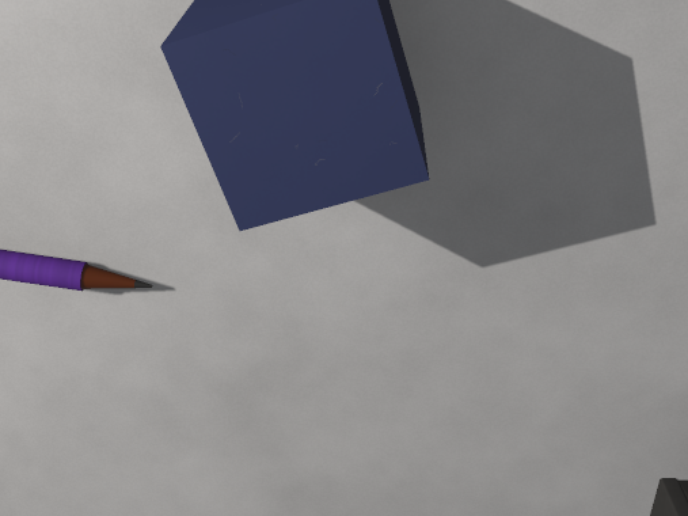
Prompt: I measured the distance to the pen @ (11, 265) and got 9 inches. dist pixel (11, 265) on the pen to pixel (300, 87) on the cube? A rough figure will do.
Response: 4 inches.

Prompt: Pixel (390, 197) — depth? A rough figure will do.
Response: 9 inches.

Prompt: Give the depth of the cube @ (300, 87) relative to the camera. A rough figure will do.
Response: 6 inches.

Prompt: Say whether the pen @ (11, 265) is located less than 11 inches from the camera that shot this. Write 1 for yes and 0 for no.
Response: 1

